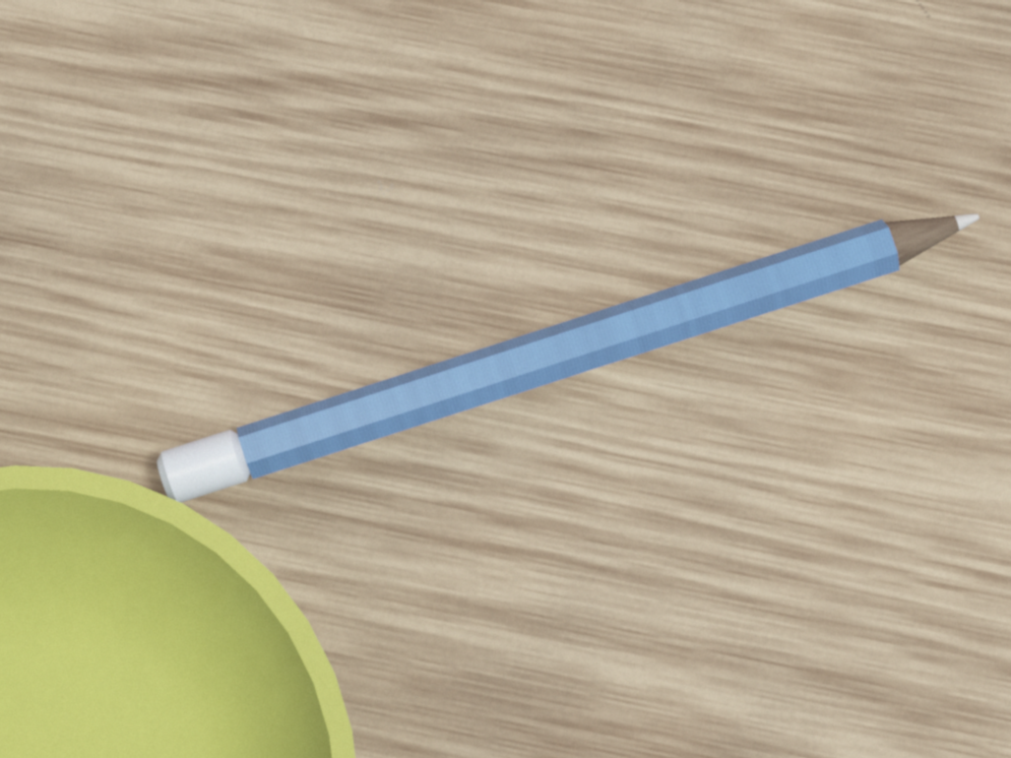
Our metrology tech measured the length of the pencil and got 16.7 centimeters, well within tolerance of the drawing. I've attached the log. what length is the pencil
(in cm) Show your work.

Physical size = 16.7 cm (as stated)
So the length is 16.7 cm.
